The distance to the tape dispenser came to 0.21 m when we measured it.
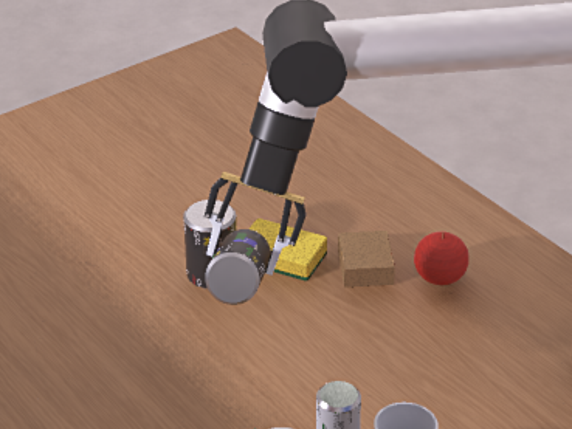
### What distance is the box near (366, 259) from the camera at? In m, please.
I'd say 2.12 m.

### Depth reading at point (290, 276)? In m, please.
Roughly 2.14 m.

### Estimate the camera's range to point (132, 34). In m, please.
Close to 3.98 m.

